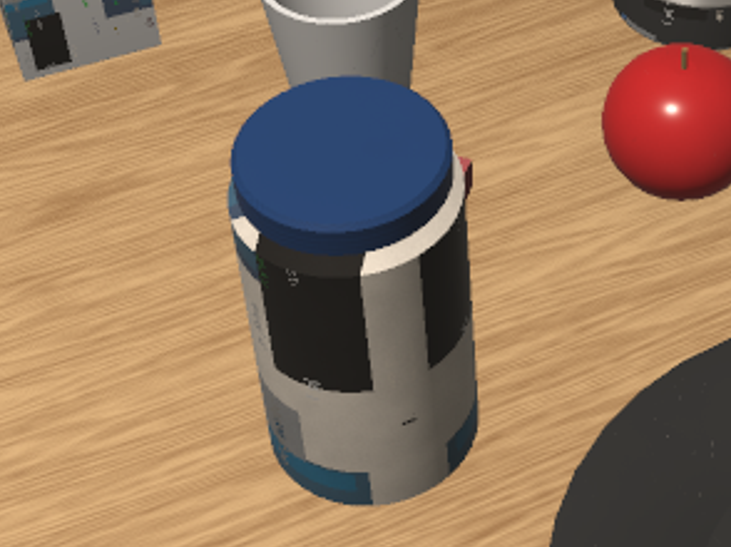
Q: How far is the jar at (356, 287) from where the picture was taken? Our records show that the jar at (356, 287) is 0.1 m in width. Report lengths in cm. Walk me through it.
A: True span = 10.0 cm, as given
Endpoints: (246, 311), (469, 270)
Span in pixels = sqrt((469 - 246)^2 + (311 - 270)^2) = 227 px
Focal length: about 2010 px
Distance = focal length * true span / span in pixels = 2010 * 10.0 / 227 = 88.5 cm
